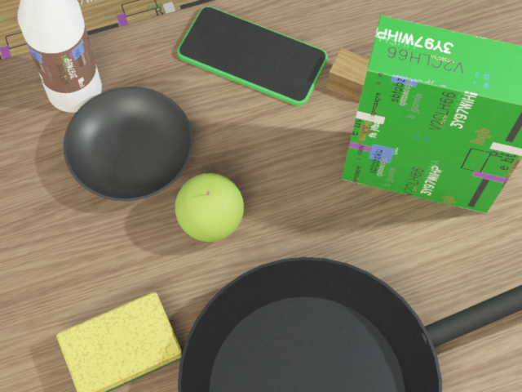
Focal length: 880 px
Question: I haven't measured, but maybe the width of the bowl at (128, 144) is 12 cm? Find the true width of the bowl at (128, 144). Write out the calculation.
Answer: Distance from the camera ≈ 91.4 cm
Edge pixels: (64, 144), (192, 144)
Apparent size = 192 − 64 = 128 px
Real size = distance from the camera × apparent size ÷ focal length = 91.4 × 128 ÷ 880 = 13.3 cm
